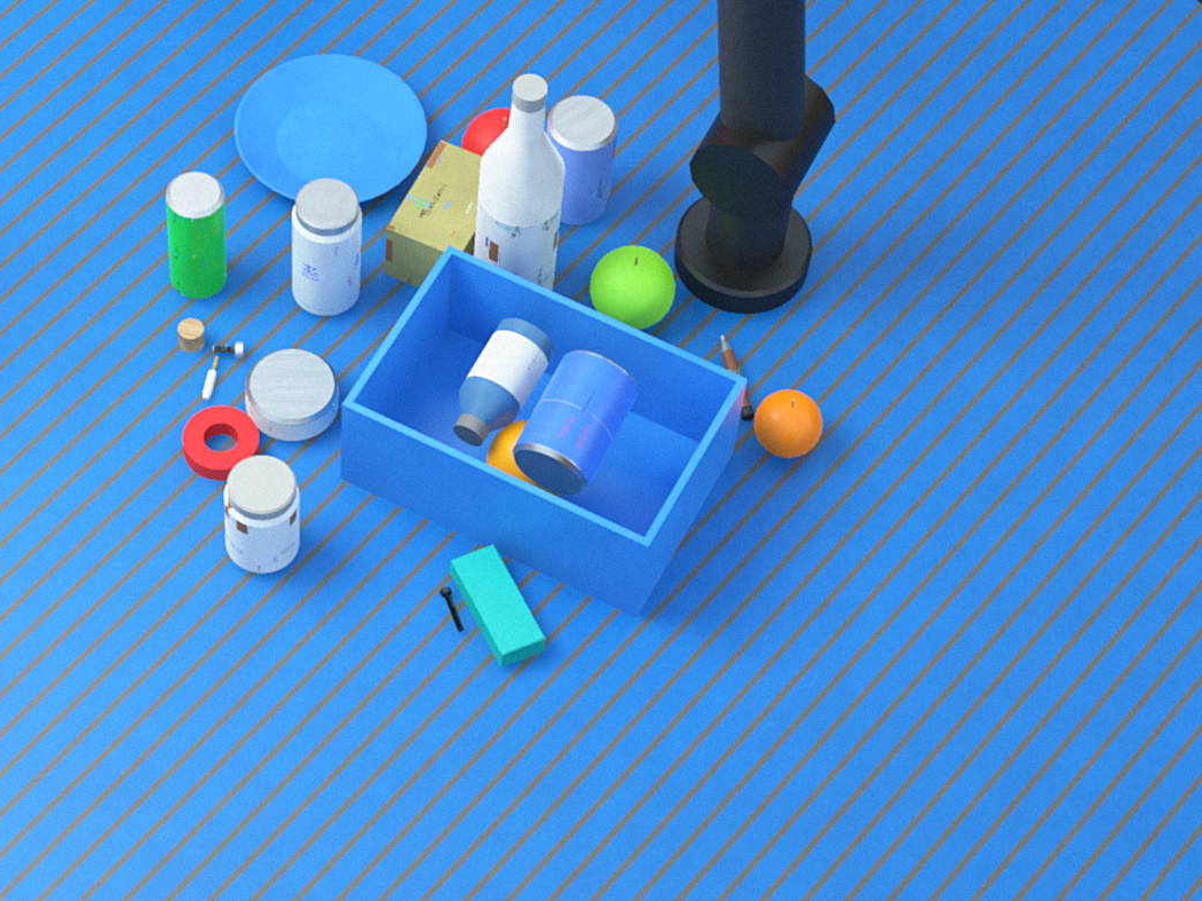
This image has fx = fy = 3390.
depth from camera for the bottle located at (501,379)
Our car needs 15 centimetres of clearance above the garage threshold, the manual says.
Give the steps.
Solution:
Real span ~ 12.3 cm
Opposite edges: (464, 441), (534, 326)
Apparent span = sqrt((534 - 464)**2 + (441 - 326)**2) = 135 px
Depth = focal length * real span / apparent span = 3390 * 12.3 / 135 = 308.9 cm
